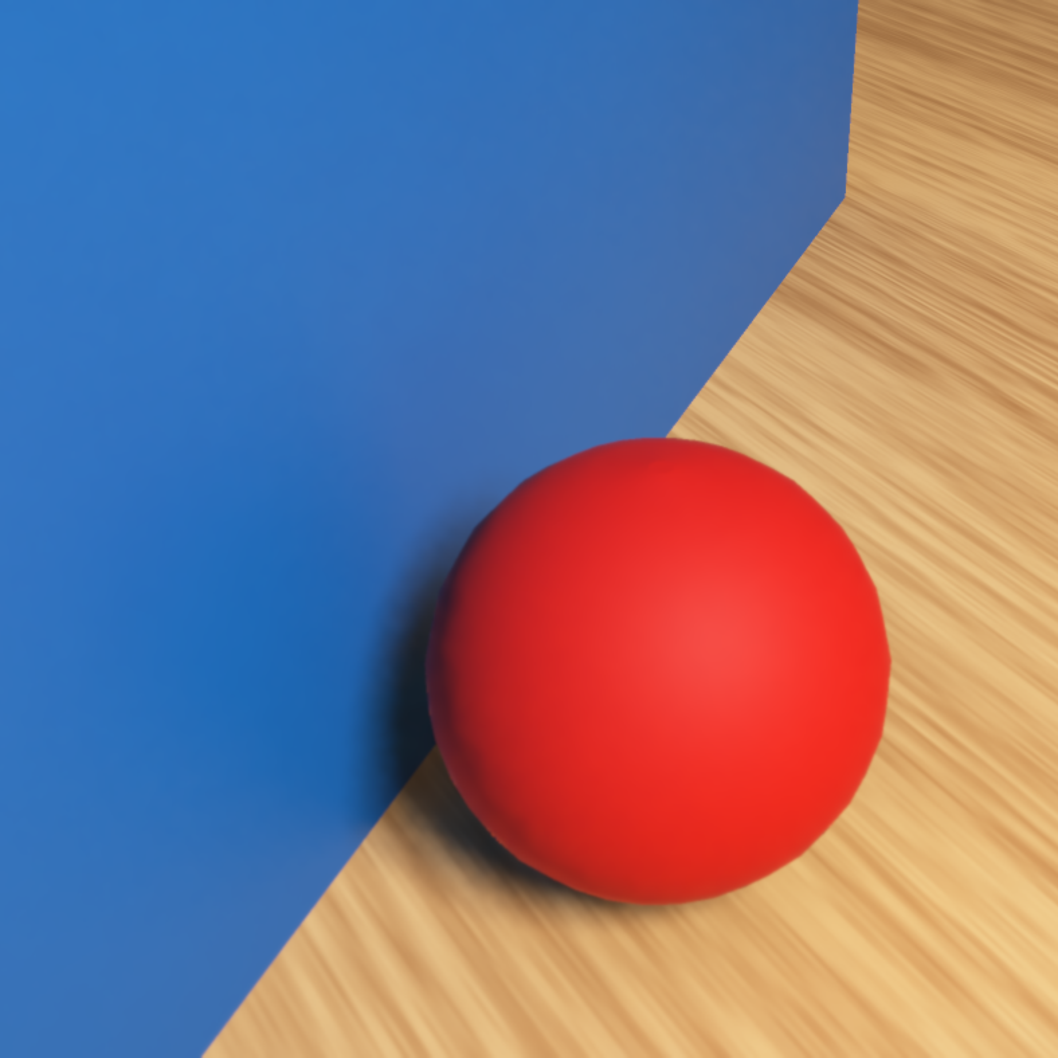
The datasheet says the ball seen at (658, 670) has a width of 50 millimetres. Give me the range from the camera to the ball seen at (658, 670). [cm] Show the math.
Real size = 5.0 cm (from the question)
Opposite edges: (493, 836), (822, 507)
Size in the image = sqrt((822 - 493)^2 + (836 - 507)^2) = 465 px
Focal length ≈ 1730 px
Distance from the camera = focal length * real size / size in the image = 1730 * 5.0 / 465 = 18.6 cm
